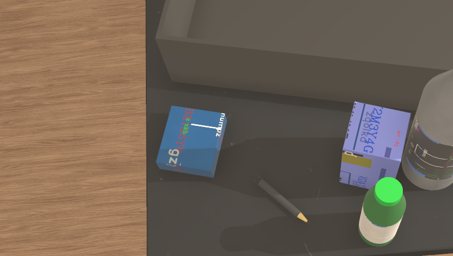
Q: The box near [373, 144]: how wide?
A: 68 mm.
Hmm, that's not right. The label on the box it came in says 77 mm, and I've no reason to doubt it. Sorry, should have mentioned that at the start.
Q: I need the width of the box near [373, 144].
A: 77 mm.
